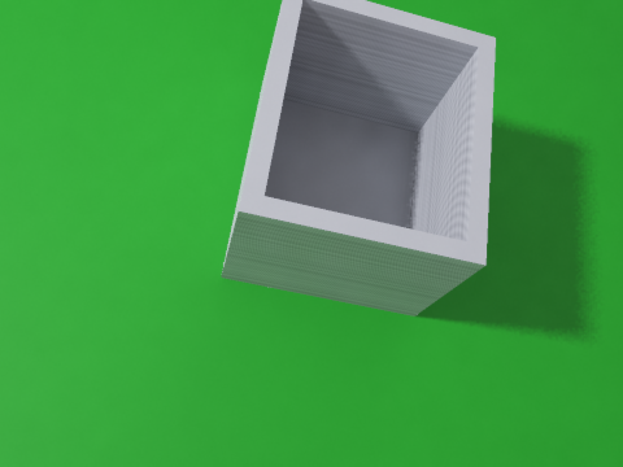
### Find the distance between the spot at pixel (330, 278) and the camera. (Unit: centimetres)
28.6 centimetres

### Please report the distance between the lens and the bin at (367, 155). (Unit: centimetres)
34.4 centimetres

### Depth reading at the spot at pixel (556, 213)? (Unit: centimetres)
35.9 centimetres

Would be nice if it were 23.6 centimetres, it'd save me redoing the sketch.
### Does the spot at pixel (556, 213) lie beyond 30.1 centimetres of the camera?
yes

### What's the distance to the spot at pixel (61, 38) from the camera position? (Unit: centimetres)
33.5 centimetres

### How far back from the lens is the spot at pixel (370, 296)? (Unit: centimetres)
30.1 centimetres

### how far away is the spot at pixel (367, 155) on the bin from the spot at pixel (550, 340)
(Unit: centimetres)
13.4 centimetres

